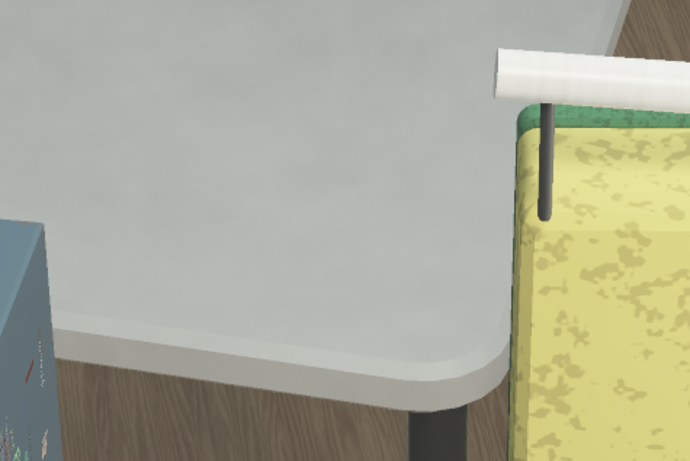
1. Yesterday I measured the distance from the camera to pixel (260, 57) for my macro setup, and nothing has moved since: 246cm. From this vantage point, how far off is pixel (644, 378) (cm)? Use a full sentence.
The range from the camera to pixel (644, 378) is 75.4cm.
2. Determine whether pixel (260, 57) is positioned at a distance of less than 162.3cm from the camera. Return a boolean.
False
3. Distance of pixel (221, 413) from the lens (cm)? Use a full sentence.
Seen from the camera, pixel (221, 413) lies at a depth of 313.4cm.
